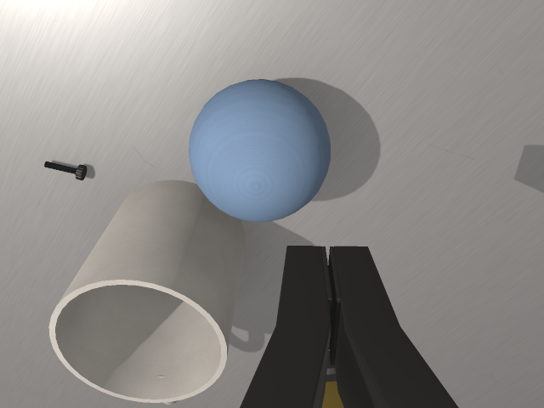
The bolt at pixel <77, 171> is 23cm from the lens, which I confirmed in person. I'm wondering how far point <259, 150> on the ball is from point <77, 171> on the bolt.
Taking depth into account, point <77, 171> on the bolt and point <259, 150> on the ball are 11.4cm apart.
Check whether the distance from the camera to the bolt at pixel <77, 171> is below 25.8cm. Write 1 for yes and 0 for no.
1
